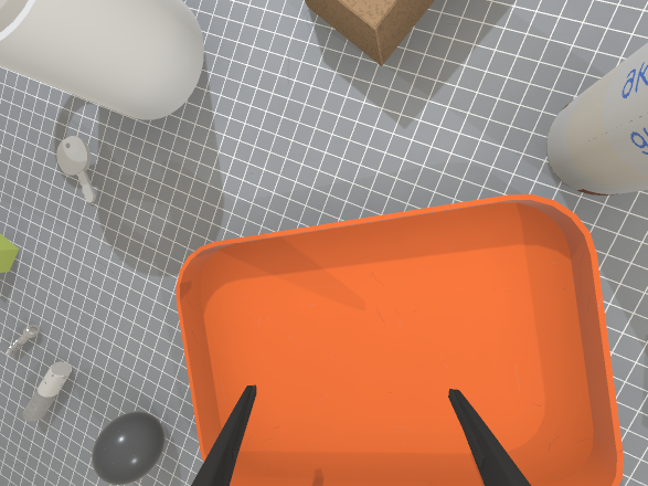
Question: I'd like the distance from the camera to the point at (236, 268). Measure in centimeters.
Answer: 22 centimeters

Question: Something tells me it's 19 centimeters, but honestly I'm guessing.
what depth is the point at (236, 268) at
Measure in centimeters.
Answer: 22 centimeters

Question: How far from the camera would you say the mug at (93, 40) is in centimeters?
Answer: 16 centimeters

